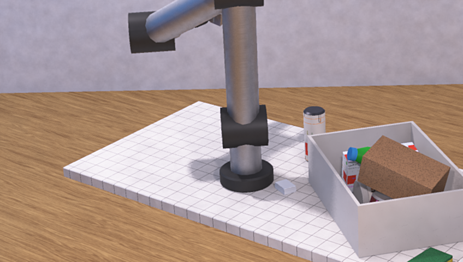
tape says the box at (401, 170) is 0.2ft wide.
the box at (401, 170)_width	0.2ft
